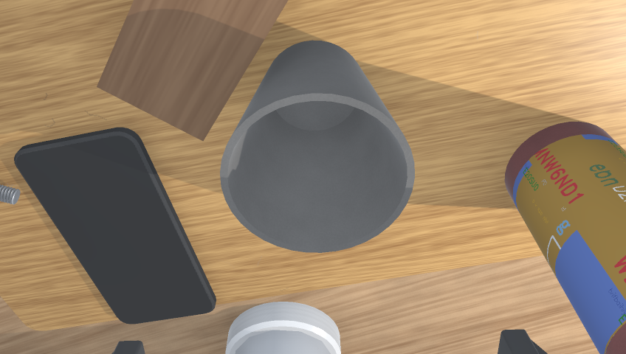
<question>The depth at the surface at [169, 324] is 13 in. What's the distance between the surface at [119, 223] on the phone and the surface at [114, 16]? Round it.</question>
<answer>4 in</answer>
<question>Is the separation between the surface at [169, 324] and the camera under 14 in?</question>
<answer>Yes.</answer>
